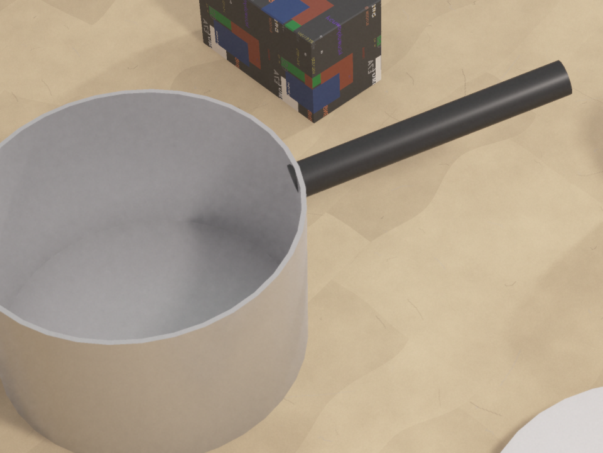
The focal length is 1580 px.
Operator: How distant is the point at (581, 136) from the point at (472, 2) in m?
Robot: 0.162 meters.
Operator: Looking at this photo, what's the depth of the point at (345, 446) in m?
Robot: 0.925 meters.
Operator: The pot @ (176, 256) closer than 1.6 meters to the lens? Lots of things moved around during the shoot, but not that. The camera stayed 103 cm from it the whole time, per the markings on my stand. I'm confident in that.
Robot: Yes.
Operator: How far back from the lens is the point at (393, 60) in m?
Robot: 1.16 meters.
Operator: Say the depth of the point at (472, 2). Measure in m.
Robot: 1.201 meters.
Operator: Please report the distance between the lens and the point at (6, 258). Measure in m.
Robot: 0.987 meters.
